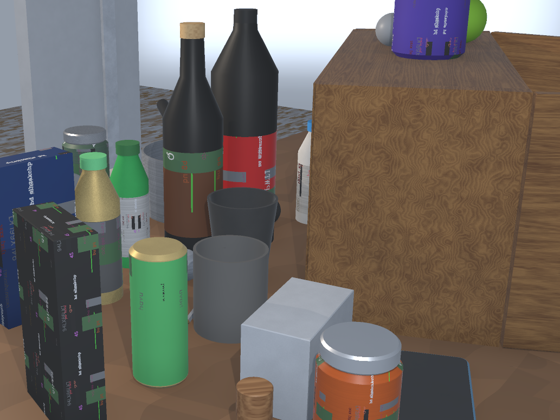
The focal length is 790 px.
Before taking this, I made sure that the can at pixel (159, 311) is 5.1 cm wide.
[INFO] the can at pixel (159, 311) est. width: 5.1 cm
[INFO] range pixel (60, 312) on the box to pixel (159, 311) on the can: 11.2 cm
